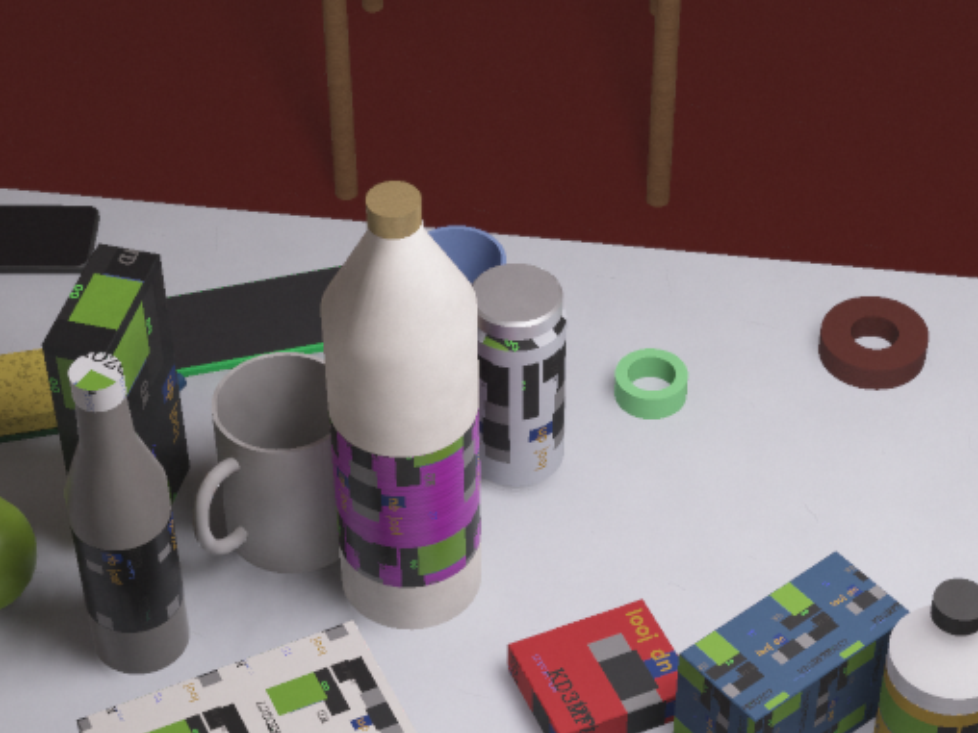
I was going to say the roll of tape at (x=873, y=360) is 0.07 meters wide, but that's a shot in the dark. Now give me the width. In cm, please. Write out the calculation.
Distance from the camera ≈ 167.1 cm
Edge pixels: (819, 343), (926, 343)
Apparent size = 926 - 819 = 107 px
Focal length ≈ 2500 px
True size = distance from the camera × apparent size / focal length = 167.1 × 107 / 2500 = 7.2 cm
